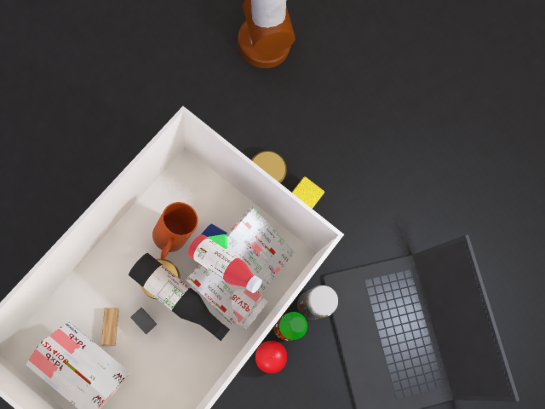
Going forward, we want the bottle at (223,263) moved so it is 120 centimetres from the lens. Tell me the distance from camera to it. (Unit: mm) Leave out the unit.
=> 1142
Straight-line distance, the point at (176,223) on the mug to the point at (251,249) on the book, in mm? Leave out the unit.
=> 191
